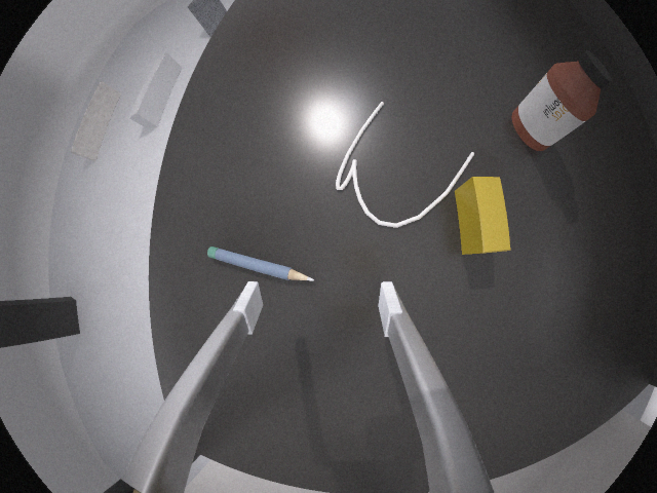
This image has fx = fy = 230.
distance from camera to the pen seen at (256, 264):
18.5 cm
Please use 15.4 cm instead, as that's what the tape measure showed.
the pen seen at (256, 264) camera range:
15.4 cm
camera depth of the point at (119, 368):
96 cm
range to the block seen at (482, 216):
11 cm
